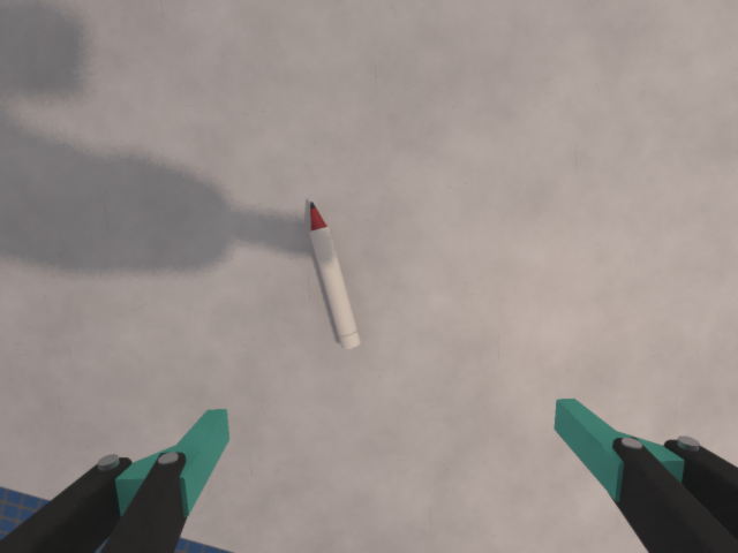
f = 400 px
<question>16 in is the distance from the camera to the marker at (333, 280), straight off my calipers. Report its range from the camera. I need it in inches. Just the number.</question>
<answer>16</answer>
